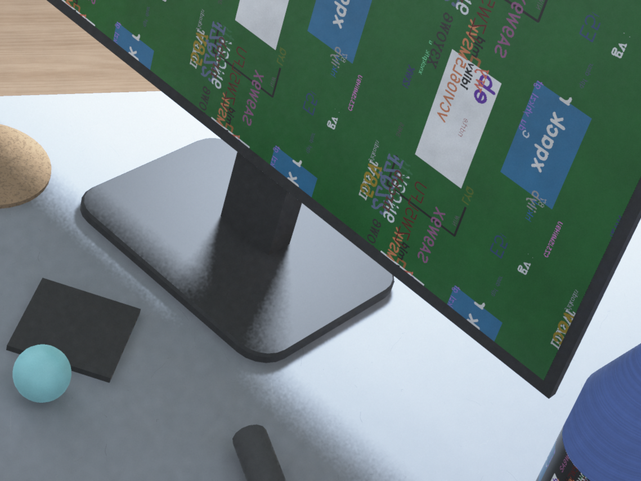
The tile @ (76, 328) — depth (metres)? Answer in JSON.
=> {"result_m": 1.144}
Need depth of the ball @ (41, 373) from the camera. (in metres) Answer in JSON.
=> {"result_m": 1.063}
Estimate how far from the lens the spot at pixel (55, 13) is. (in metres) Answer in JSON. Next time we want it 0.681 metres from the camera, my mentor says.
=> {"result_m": 2.563}
